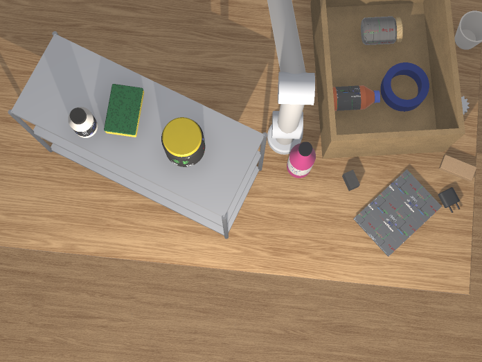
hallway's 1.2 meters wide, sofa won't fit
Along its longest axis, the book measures 0.18 meters.
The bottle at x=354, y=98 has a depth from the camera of 2.24 meters.
